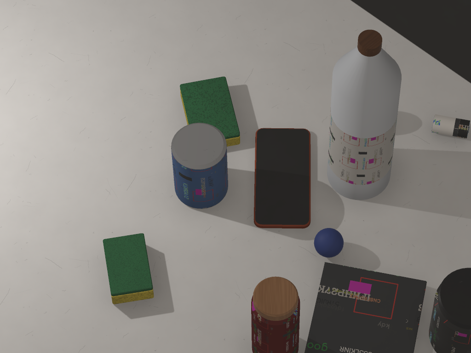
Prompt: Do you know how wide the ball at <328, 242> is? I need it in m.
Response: Approx. 0.04 metres.

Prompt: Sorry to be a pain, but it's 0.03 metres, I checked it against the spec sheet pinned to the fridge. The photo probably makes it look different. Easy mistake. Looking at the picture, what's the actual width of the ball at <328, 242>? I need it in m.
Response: 0.03 metres.

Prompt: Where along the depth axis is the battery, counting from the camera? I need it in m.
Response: Approx. 1.85 metres.

